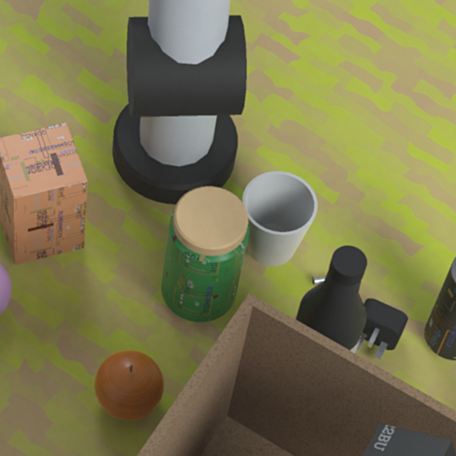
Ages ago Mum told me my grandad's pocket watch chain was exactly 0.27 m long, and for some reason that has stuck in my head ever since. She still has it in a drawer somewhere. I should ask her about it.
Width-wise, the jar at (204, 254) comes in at 0.07 m.
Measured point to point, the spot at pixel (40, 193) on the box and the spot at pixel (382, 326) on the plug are 0.35 m apart.
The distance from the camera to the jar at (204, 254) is 1.51 m.
